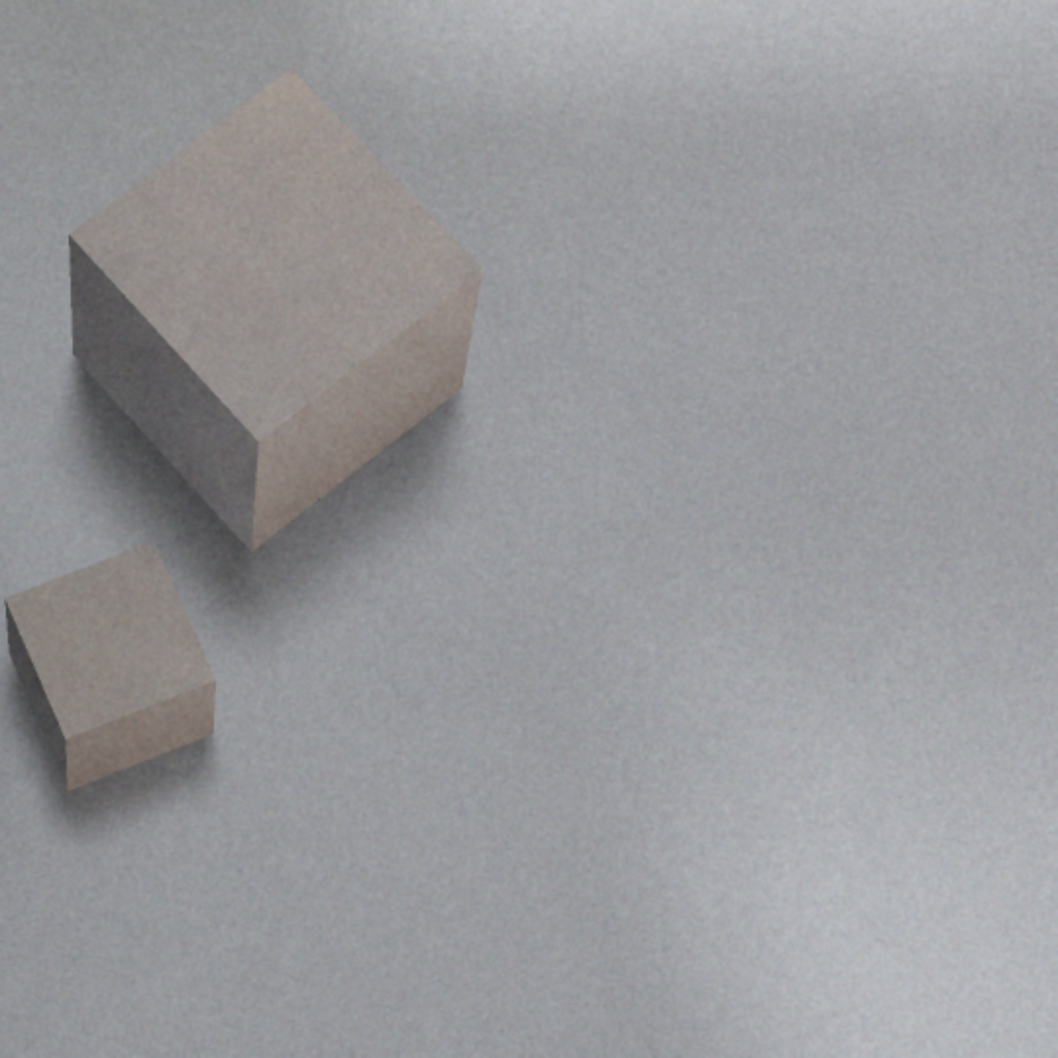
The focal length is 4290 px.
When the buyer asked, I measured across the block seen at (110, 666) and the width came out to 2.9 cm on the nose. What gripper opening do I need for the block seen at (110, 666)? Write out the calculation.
Real size ≈ 2.9 cm, as given
Answer: 2.9 cm
